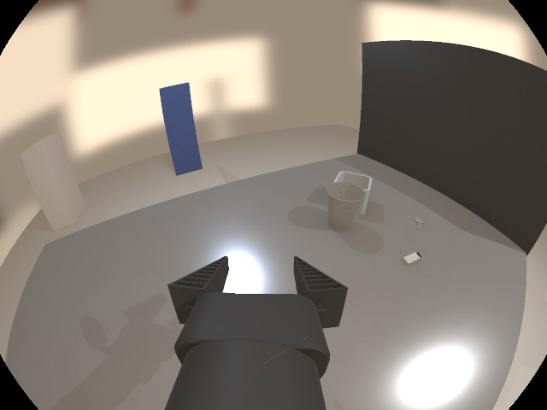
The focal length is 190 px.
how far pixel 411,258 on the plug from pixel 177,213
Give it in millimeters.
That's roughly 628 millimetres.
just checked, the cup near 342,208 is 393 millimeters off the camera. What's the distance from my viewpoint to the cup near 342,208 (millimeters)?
393 millimetres from the camera.
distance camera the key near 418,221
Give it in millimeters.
438 millimetres.
